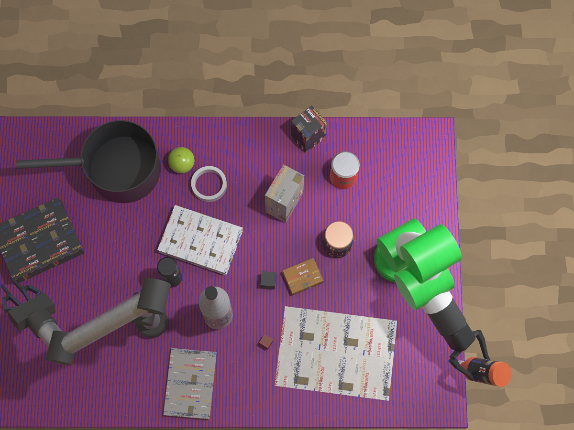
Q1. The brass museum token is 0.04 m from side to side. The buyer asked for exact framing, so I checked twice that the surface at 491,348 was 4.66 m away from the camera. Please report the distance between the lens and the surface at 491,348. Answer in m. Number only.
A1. 4.66

